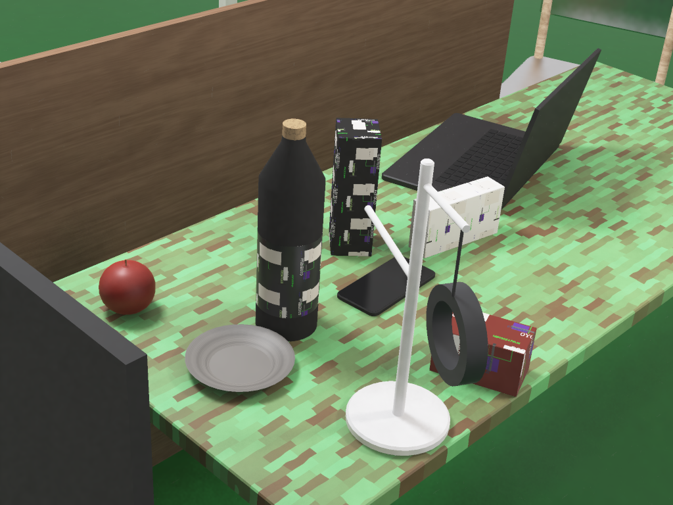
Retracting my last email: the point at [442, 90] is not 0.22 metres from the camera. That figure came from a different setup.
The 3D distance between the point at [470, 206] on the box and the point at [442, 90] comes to 0.89 metres.
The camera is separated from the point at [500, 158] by 1.95 metres.
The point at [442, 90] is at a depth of 2.5 metres.
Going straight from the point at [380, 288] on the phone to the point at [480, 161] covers 0.48 metres.
